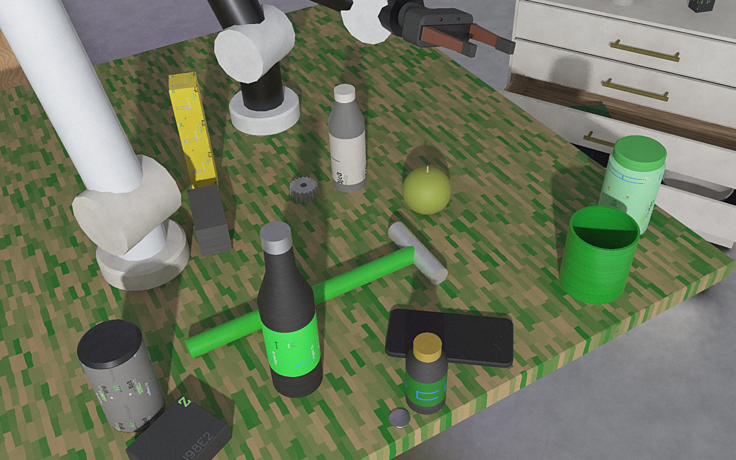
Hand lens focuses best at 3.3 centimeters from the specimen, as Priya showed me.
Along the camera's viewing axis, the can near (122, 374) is 74.3 centimeters out.
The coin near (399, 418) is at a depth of 81.1 centimeters.
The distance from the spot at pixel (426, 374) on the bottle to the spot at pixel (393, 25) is 58.6 centimeters.
